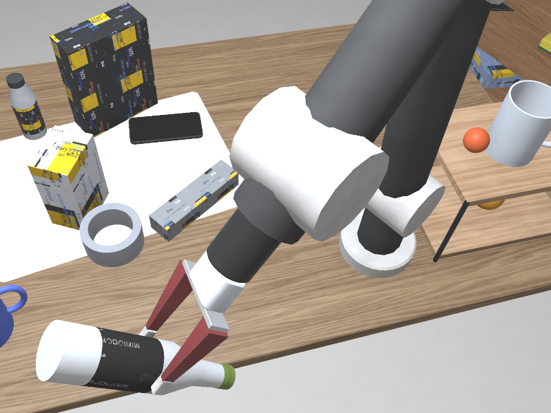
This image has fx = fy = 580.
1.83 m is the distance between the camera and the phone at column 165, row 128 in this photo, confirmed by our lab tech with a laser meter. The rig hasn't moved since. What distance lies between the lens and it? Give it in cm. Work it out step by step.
Depth ≈ 183.0 cm, as given
Answer: 183.0 cm
